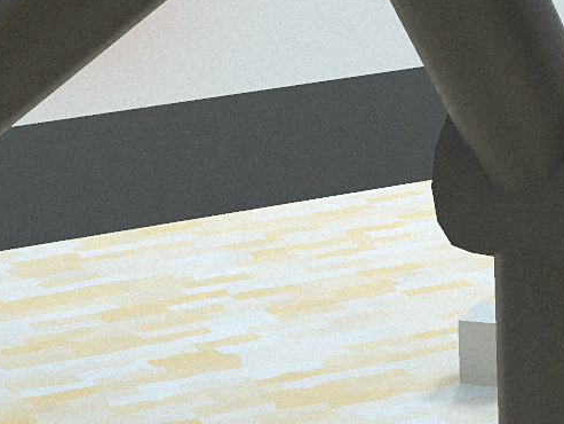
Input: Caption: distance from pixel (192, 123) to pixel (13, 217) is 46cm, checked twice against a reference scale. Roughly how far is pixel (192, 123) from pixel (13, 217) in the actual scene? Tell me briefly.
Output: It's 46cm, as stated.
